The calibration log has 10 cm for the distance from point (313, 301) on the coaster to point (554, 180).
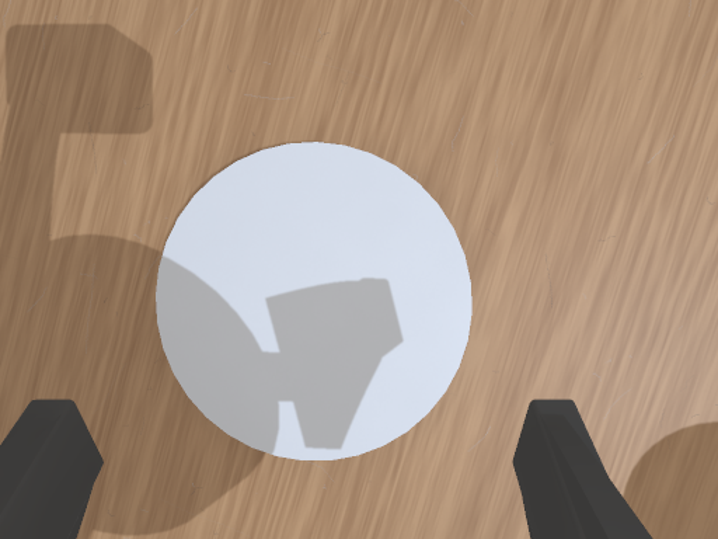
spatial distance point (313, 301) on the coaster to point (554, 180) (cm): 10
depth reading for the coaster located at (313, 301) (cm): 19
